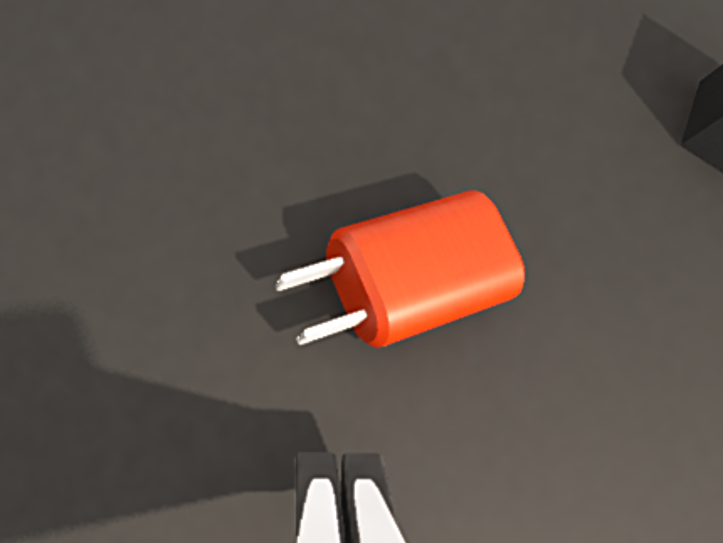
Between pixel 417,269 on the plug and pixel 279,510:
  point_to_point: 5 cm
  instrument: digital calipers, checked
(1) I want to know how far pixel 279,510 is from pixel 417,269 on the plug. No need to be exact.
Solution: 5 cm
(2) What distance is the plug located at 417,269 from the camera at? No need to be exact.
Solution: 14 cm
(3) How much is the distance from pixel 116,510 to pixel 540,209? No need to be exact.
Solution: 11 cm
